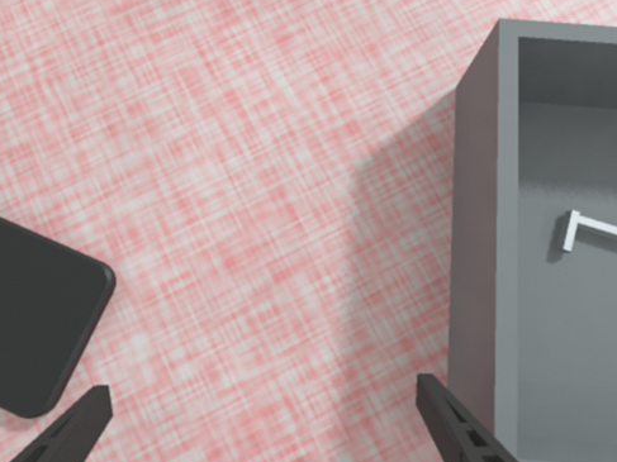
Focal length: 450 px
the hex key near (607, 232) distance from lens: 19.7 cm
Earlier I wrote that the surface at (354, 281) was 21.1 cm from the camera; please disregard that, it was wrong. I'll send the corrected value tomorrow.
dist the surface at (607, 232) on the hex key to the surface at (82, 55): 25.1 cm
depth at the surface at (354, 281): 19.7 cm
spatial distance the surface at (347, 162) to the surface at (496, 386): 11.3 cm
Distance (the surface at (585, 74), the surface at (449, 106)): 5.4 cm
